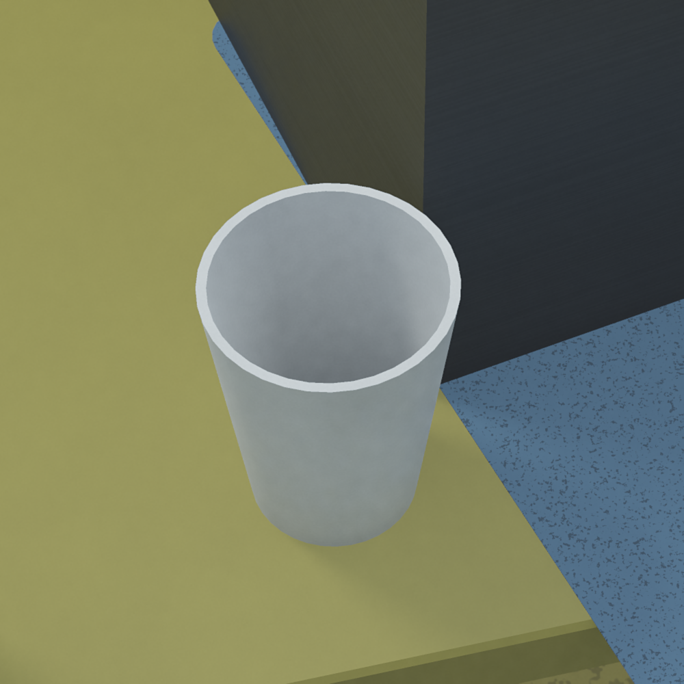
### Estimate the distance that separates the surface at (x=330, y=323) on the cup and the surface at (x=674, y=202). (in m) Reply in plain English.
My estimate is 0.117 meters.

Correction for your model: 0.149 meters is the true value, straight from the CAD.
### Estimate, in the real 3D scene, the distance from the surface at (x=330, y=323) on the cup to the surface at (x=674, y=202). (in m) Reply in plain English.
I get 0.149 meters.

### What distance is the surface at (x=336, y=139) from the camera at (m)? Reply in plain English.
1.004 meters from the camera.

